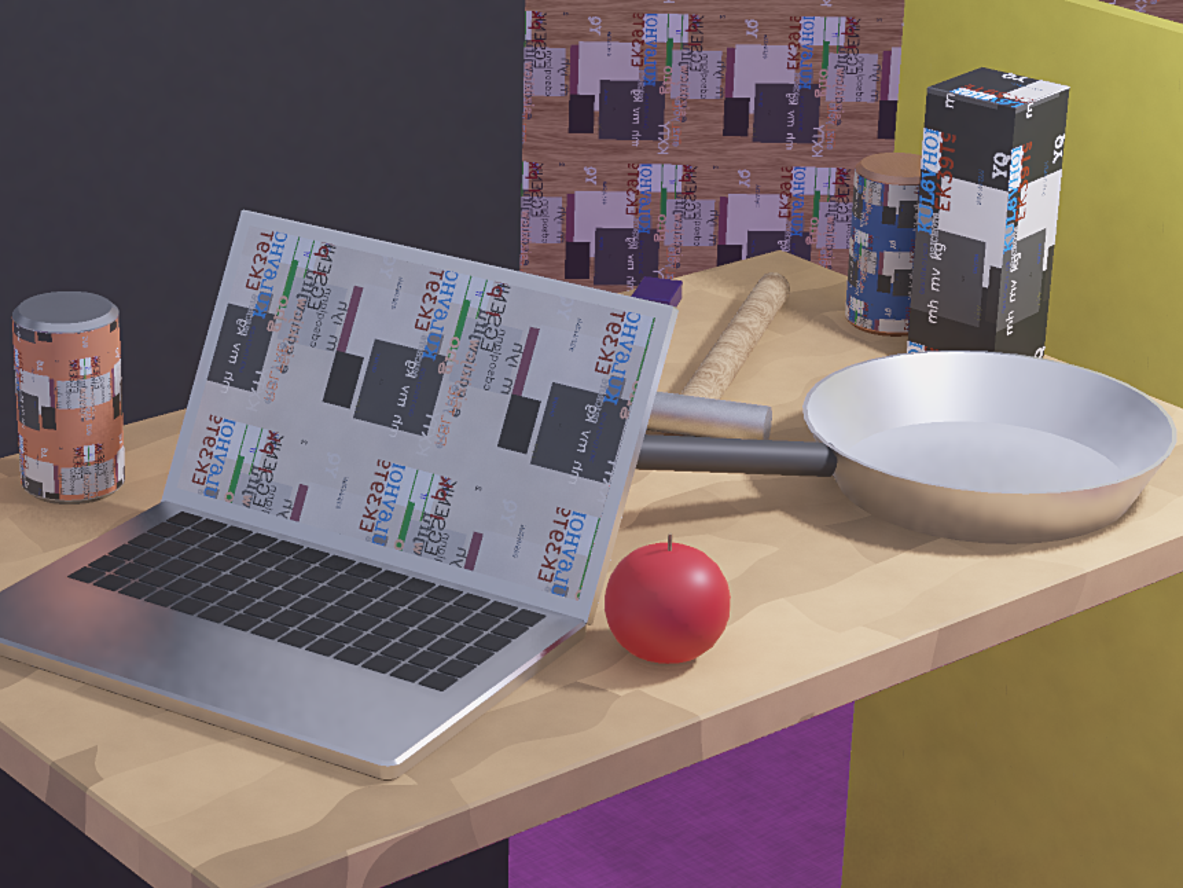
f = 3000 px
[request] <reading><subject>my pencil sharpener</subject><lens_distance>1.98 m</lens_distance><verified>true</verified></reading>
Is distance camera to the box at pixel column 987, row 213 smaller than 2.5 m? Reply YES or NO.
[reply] YES
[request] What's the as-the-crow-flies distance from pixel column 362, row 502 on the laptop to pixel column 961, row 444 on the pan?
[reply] 0.44 m
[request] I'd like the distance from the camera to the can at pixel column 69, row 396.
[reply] 1.86 m
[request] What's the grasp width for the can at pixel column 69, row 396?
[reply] 0.06 m
